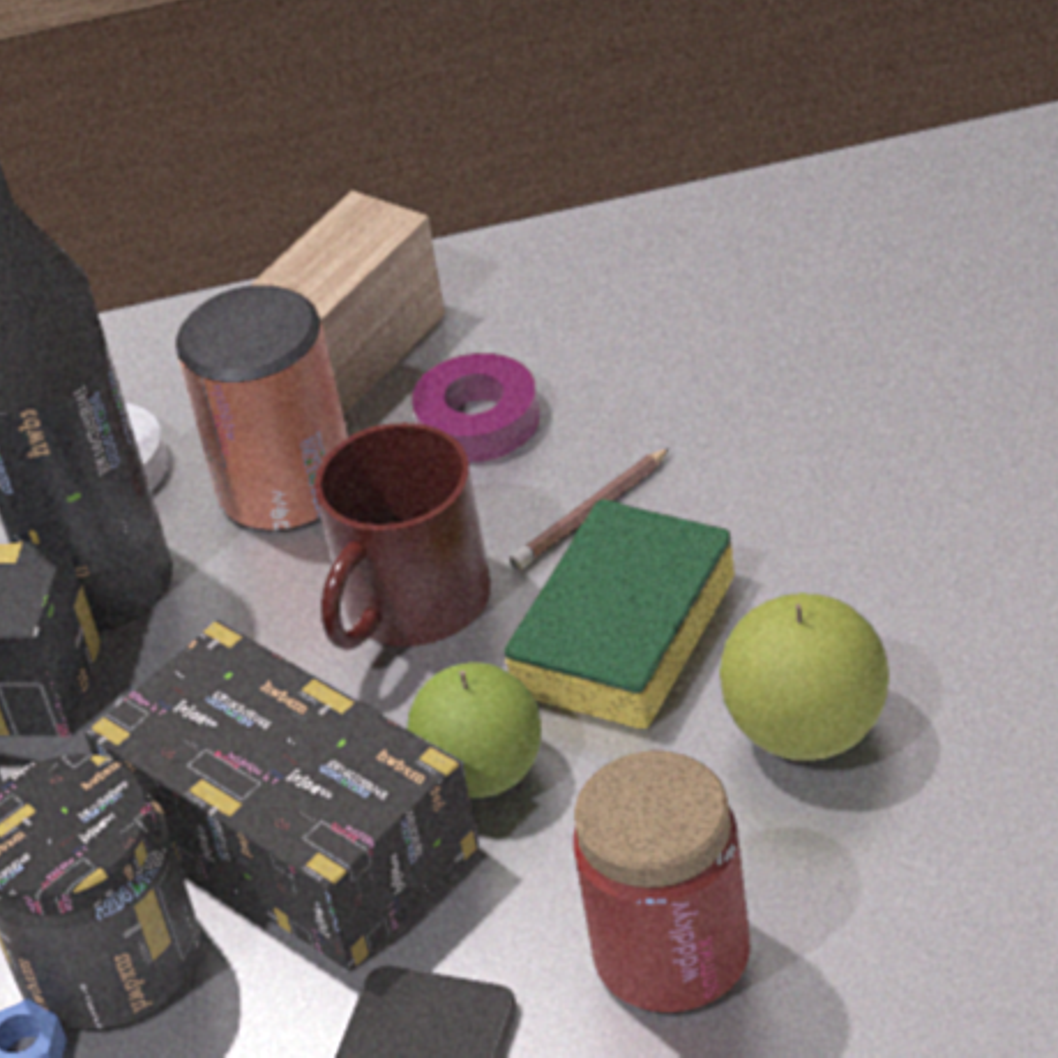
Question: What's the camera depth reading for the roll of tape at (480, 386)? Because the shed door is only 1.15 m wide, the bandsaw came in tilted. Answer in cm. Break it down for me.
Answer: Physical size ~ 6.6 cm
Endpoints: (413, 407), (538, 407)
Size in pixels = 538 - 413 = 125 px
Focal length ~ 2770 px
Depth = focal length * physical size / size in pixels = 2770 * 6.6 / 125 = 146.3 cm
